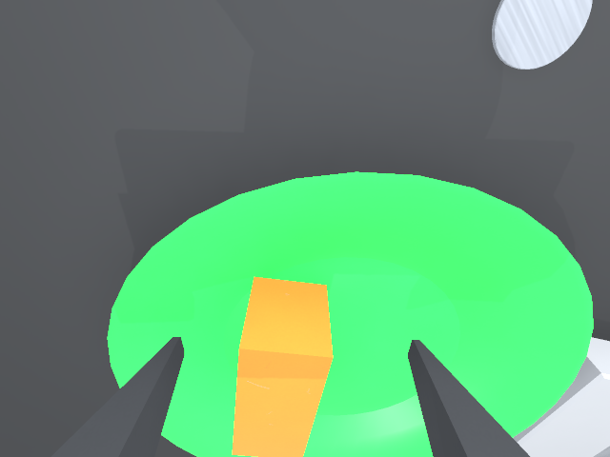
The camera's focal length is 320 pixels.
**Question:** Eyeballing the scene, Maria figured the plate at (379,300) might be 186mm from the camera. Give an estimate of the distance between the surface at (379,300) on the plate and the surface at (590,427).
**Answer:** 125mm

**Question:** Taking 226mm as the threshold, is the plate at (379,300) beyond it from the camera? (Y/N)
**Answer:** N

